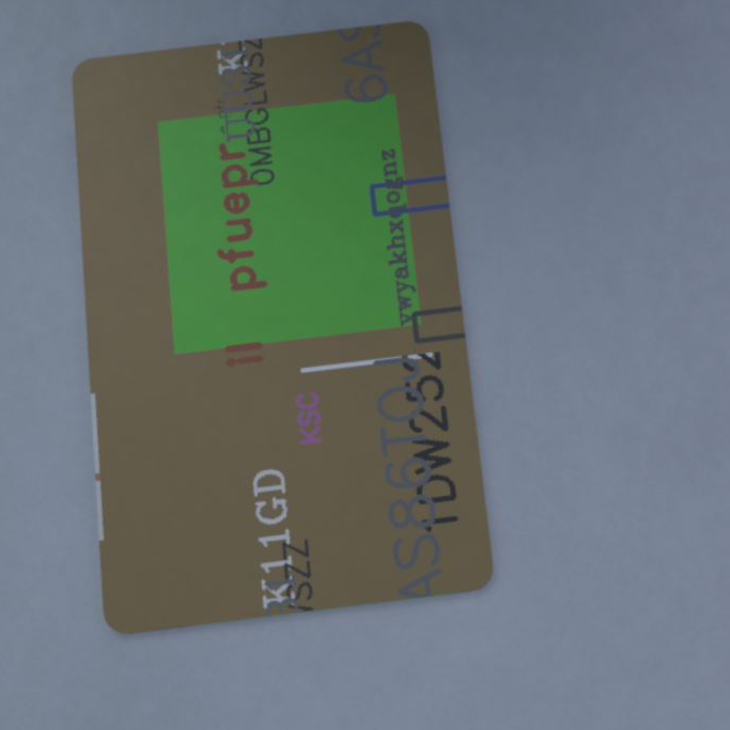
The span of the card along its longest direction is 3 inches.
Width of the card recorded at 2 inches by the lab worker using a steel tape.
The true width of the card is 2 inches.
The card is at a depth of 9 inches.
